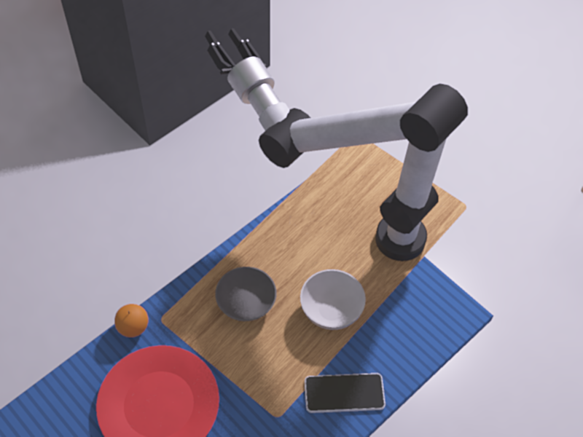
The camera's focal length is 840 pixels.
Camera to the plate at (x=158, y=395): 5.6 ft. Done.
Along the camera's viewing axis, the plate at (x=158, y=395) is 5.6 ft out.
